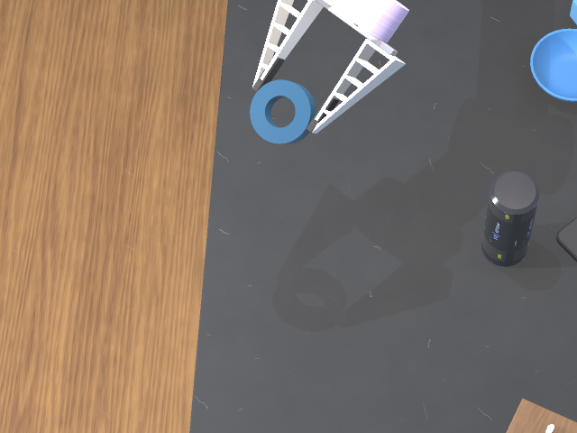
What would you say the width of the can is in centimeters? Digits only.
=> 5
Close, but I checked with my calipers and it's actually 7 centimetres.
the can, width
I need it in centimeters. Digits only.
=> 7
